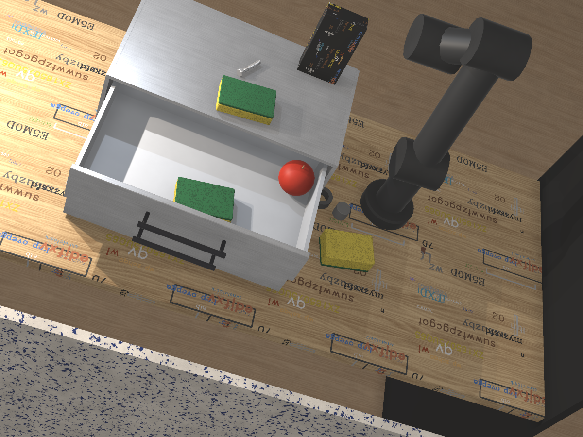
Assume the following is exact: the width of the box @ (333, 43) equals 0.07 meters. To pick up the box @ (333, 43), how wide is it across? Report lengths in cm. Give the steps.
Real size = 7.0 cm (from the question)
Answer: 7.0 cm
